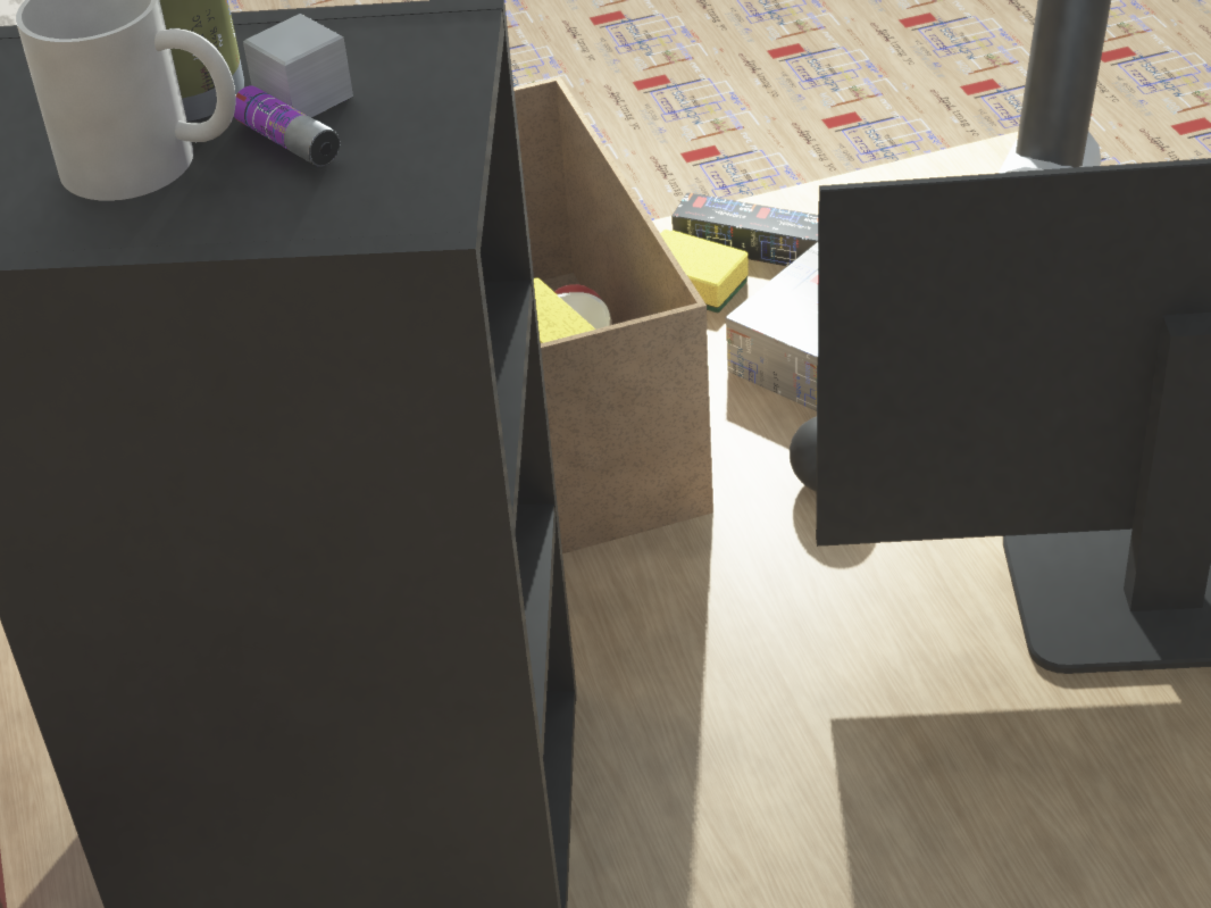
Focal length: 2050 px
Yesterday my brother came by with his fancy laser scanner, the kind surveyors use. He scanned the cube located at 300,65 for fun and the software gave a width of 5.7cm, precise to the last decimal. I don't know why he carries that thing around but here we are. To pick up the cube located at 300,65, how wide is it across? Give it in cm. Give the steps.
Real size ≈ 5.7 cm (your figure)
So the width is 5.7 cm.
